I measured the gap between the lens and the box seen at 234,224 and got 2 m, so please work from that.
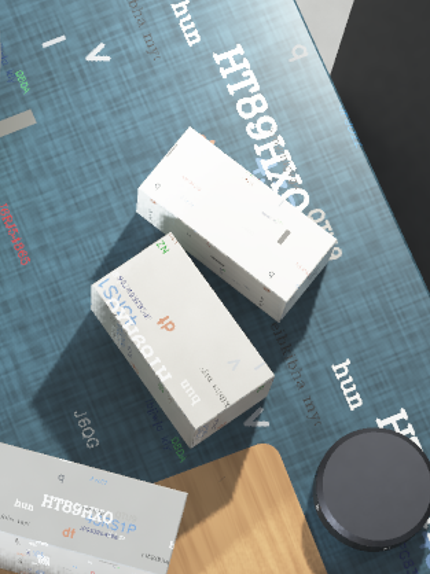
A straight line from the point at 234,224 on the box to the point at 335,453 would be 0.2 m long.
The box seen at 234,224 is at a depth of 2 m.
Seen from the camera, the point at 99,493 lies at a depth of 1.79 m.
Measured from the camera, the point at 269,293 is 2 m away.
